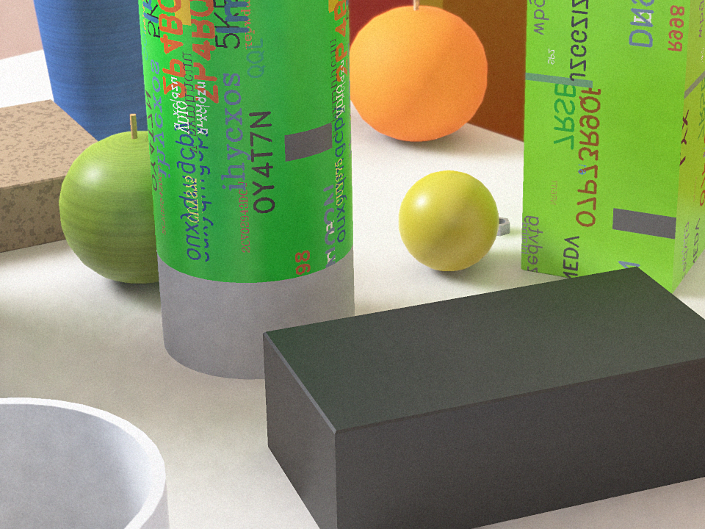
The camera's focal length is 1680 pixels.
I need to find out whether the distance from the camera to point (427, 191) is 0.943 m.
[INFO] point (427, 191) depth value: 0.699 m
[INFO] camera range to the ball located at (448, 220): 0.693 m
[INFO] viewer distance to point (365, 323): 0.571 m
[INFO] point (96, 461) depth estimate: 0.42 m
